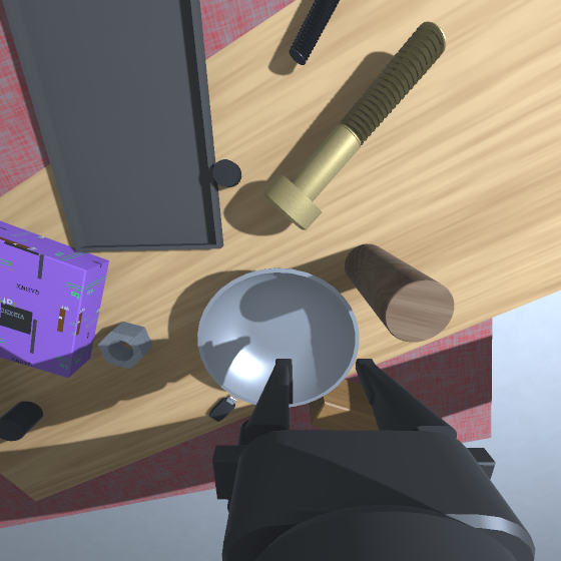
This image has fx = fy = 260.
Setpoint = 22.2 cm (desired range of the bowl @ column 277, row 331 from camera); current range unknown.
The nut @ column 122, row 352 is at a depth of 22.4 cm.
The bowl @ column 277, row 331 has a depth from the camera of 22.1 cm.
